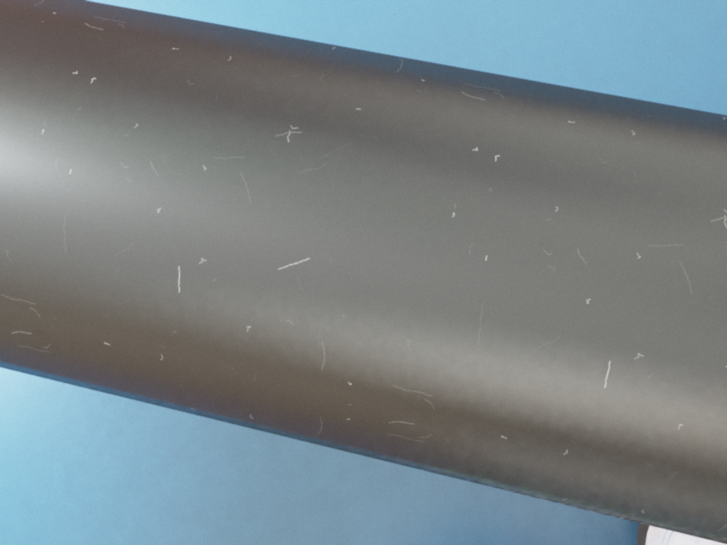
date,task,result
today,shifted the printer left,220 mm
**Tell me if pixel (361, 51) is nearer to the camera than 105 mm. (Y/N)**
N

